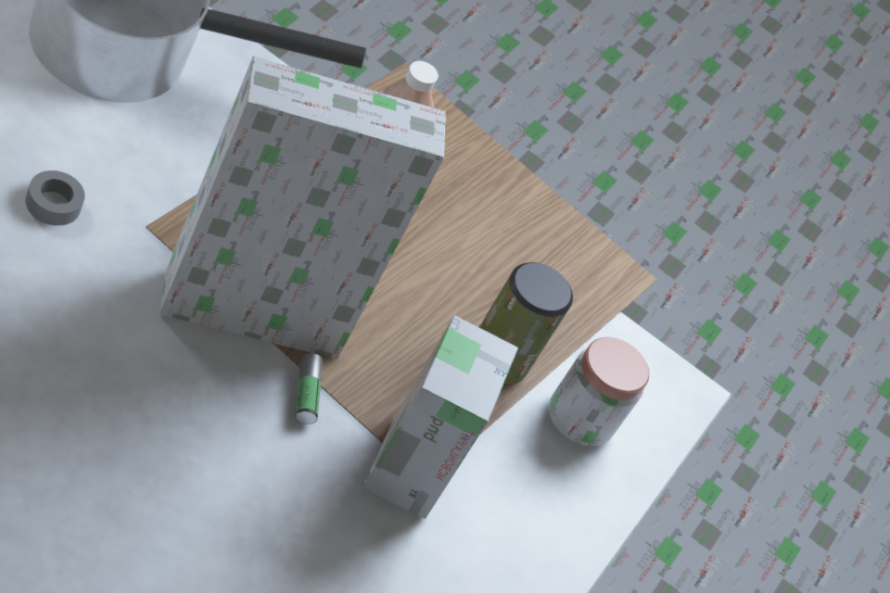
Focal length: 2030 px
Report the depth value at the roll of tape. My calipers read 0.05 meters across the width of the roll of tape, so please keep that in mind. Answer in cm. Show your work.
True size: about 5.0 cm (from the question)
Edges: (28, 189), (81, 206)
Size in pixels = sqrt((81 - 28)^2 + (206 - 189)^2) = 56 px
Distance from the camera = focal length * true size / size in pixels = 2030 * 5.0 / 56 = 181.2 cm
